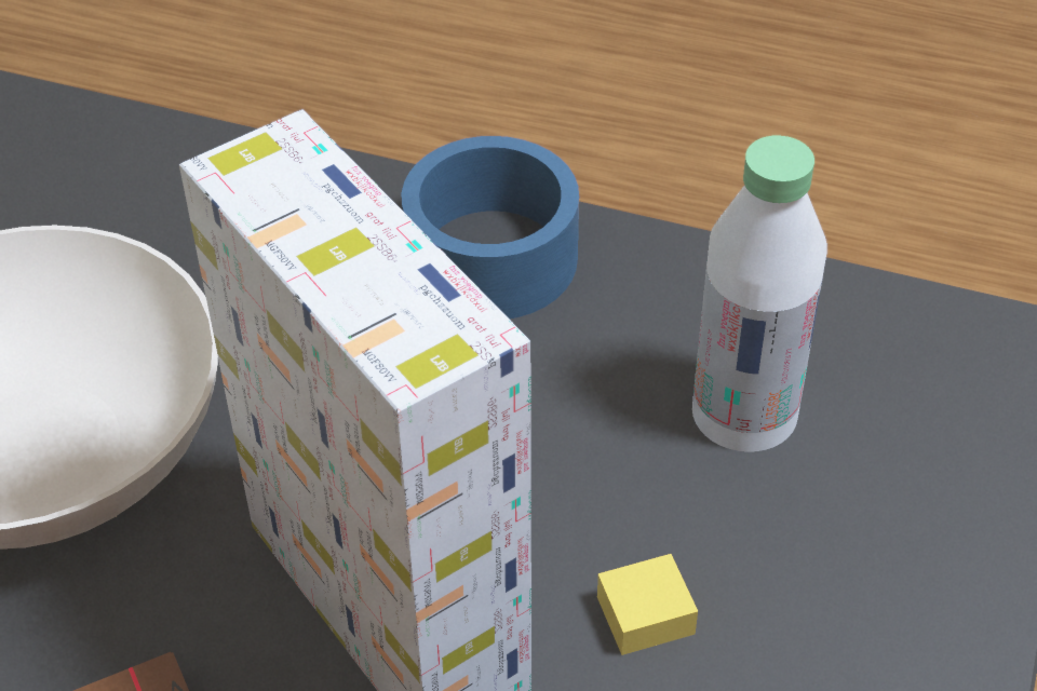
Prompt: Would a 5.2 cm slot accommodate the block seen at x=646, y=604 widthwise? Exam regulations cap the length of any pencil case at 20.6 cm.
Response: Yes.

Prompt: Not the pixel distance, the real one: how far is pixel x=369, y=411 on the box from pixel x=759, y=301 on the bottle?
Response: 24.8 cm.

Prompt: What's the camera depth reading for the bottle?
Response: 79 cm.

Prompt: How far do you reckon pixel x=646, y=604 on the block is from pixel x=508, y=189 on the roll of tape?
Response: 28.5 cm.

